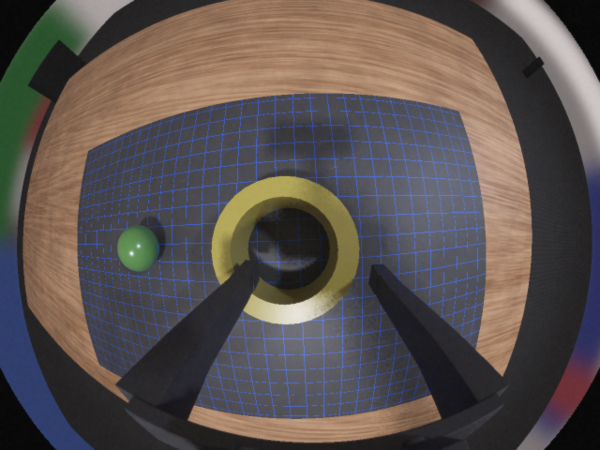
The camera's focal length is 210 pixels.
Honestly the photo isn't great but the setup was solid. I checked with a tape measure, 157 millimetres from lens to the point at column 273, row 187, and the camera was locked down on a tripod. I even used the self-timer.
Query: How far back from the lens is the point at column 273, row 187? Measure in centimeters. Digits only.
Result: 15.7
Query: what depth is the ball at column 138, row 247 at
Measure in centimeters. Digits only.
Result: 16.4
